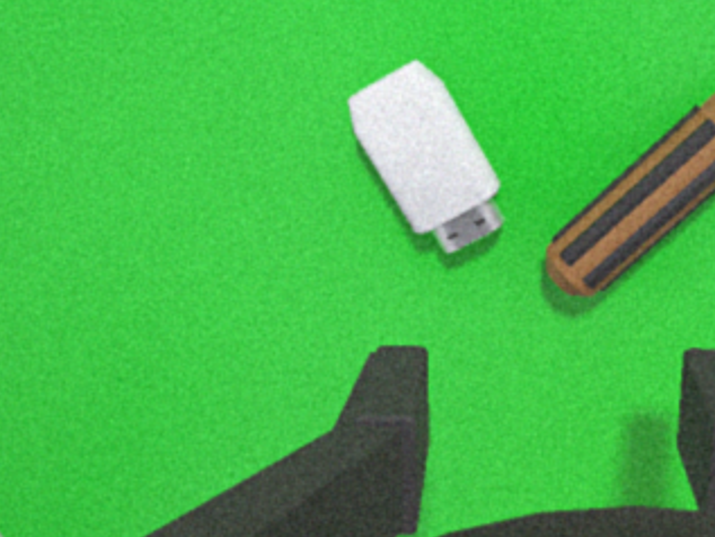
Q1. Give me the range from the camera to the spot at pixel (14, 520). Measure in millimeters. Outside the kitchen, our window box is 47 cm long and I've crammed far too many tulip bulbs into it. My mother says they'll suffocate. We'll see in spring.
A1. 238 mm.

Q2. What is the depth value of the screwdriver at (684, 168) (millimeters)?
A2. 168 mm.

